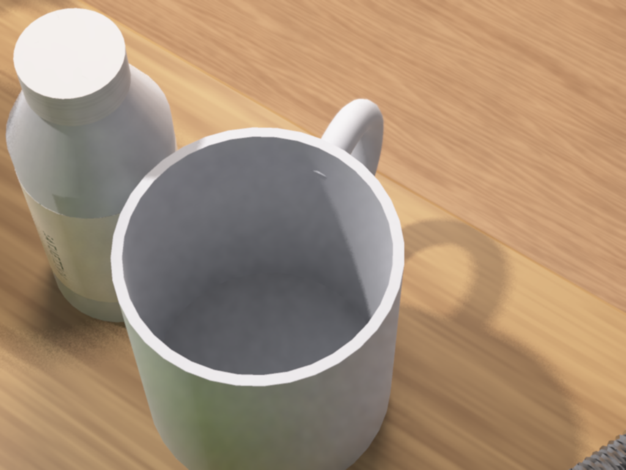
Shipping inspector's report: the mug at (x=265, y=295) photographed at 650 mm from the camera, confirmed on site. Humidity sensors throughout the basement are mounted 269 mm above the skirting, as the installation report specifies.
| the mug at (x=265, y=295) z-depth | 650 mm |
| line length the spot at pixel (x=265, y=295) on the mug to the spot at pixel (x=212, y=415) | 123 mm |
